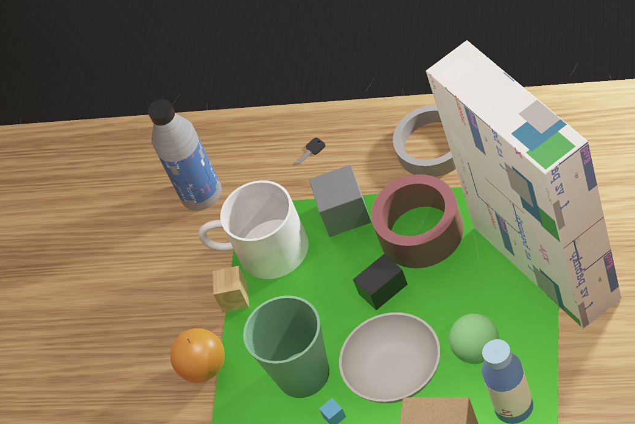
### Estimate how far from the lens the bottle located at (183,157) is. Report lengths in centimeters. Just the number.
234

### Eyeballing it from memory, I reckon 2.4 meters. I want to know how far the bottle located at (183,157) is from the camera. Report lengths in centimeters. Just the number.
234

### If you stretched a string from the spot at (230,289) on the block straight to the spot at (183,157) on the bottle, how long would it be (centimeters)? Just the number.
18

